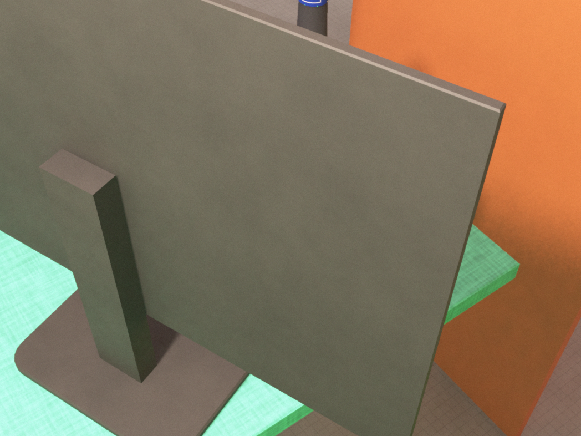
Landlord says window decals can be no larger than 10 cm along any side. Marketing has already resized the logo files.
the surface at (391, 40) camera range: 124.4 cm
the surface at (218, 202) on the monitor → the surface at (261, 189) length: 4.9 cm
